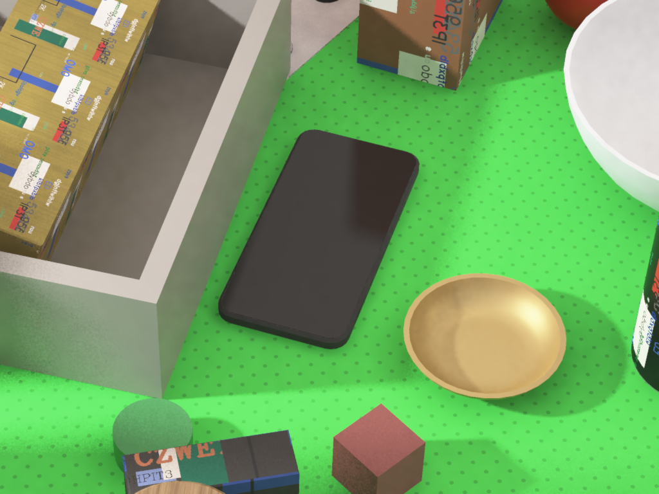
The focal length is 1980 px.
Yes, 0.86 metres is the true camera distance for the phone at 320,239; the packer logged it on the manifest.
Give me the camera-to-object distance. 0.86 metres
